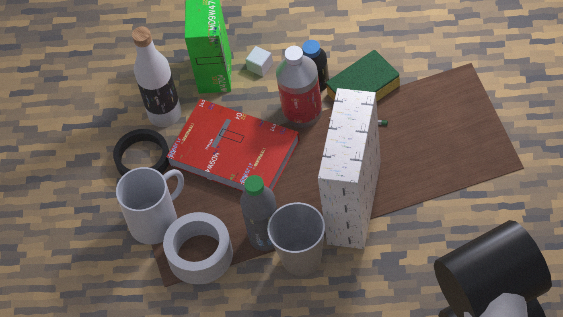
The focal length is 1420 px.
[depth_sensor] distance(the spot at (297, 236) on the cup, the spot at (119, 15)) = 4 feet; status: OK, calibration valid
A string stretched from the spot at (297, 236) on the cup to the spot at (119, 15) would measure 4 feet.
